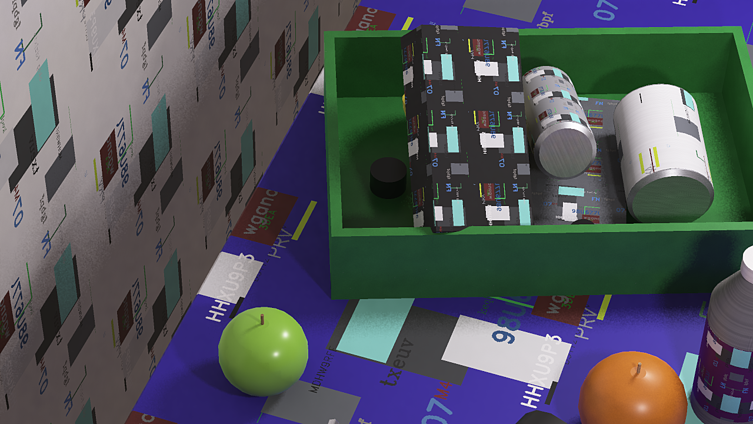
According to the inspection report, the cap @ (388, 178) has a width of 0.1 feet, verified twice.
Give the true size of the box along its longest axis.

0.5 feet

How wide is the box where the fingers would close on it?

0.3 feet

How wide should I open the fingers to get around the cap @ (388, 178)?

0.1 feet

